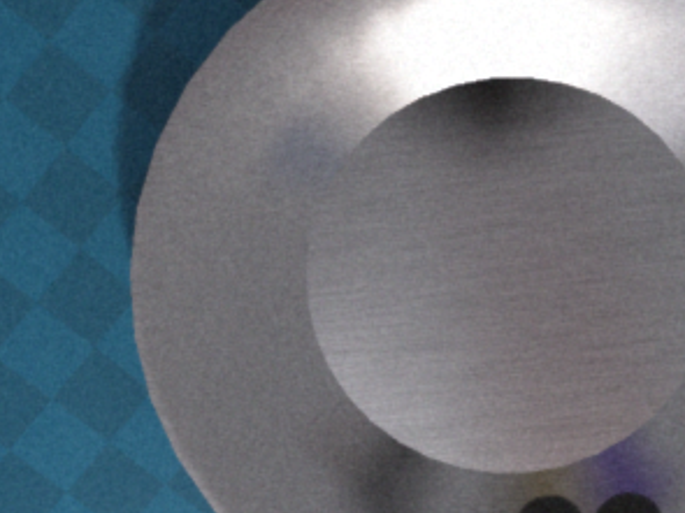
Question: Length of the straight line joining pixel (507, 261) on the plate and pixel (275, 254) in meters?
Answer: 0.059 m

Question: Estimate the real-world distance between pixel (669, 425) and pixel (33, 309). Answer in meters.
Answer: 0.17 m

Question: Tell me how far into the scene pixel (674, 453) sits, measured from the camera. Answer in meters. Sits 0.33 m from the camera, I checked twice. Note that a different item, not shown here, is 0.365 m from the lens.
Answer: 0.33 m

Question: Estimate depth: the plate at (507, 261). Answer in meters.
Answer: 0.327 m

